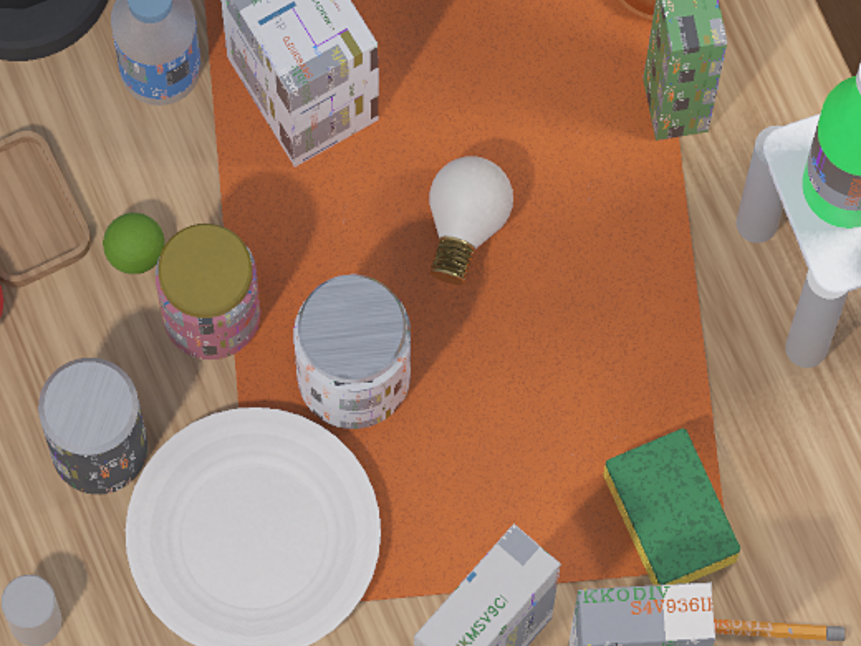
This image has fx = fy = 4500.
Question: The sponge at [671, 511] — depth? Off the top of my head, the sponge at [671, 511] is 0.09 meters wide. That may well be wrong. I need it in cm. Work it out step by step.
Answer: Real size ≈ 6.4 cm
Endpoints: (628, 530), (714, 491)
Size in pixels = √((714 - 628)² + (530 - 491)²) = 94 px
Distance = focal length · real size / size in pixels = 4500 · 6.4 / 94 = 306.4 cm
